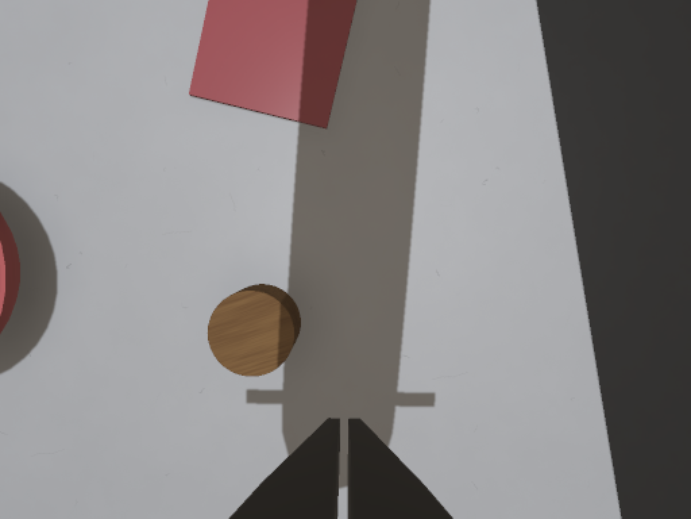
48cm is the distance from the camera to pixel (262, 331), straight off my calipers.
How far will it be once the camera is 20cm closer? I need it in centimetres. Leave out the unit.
28
